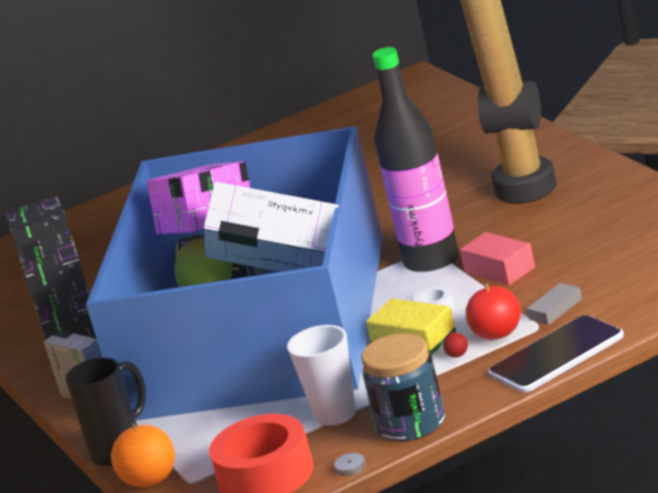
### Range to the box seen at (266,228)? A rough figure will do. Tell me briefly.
283 centimeters or so.

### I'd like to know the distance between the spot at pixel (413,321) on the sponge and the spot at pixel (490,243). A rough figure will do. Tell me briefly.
~20 centimeters

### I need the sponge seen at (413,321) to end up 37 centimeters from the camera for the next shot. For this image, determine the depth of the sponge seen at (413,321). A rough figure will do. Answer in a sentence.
The sponge seen at (413,321) sits about 281 centimeters away.

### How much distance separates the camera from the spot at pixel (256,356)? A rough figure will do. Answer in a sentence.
Its depth is about 276 centimeters.

